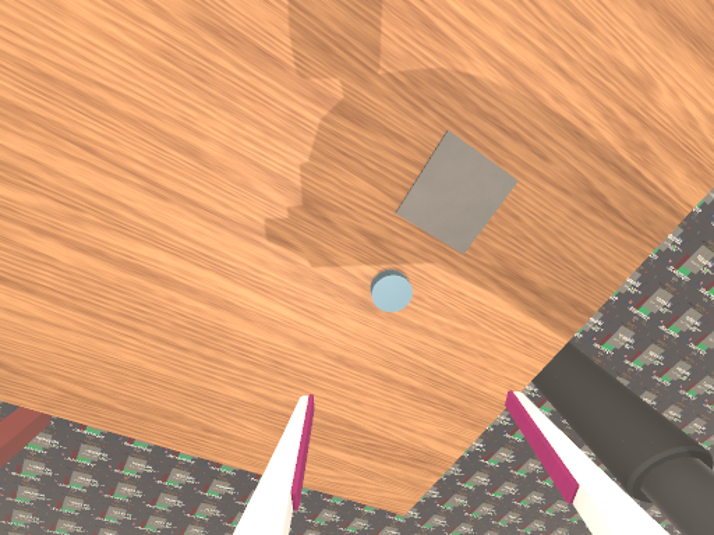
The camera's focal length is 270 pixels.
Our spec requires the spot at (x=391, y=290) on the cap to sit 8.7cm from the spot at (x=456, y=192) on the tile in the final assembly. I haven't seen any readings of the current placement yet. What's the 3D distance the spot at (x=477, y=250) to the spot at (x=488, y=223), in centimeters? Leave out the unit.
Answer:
2.1
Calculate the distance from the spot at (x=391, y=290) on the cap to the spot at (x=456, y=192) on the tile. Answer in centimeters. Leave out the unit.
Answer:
8.3
